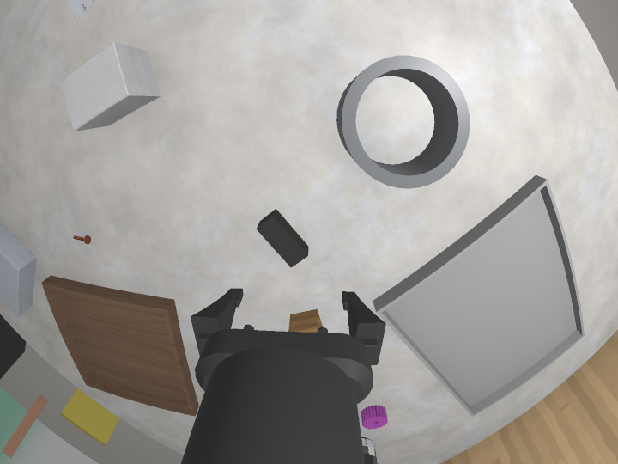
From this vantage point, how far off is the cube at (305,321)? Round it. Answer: 29 cm
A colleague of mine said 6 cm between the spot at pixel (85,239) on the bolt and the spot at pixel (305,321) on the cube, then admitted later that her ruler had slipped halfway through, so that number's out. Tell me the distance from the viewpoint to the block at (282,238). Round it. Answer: 26 cm
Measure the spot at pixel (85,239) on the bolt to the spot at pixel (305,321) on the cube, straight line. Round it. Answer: 26 cm
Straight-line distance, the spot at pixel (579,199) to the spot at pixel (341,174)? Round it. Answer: 29 cm
